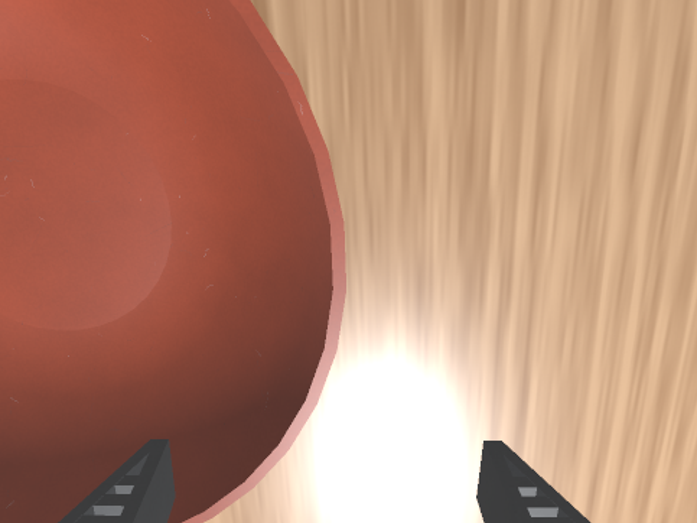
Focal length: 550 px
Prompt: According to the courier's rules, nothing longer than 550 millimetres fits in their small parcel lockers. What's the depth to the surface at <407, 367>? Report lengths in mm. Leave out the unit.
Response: 184

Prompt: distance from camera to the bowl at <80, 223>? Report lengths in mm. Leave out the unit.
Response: 161

